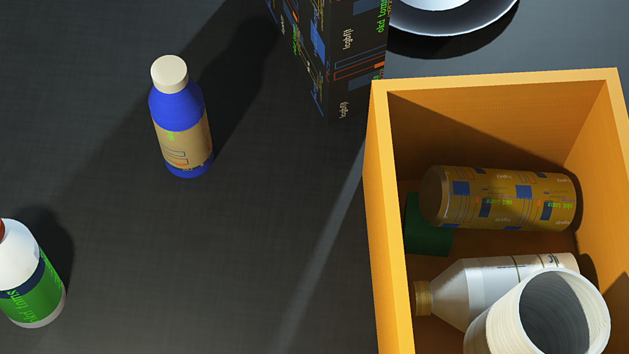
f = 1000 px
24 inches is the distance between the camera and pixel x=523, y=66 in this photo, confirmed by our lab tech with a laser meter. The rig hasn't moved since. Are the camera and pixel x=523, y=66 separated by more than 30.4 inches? No.
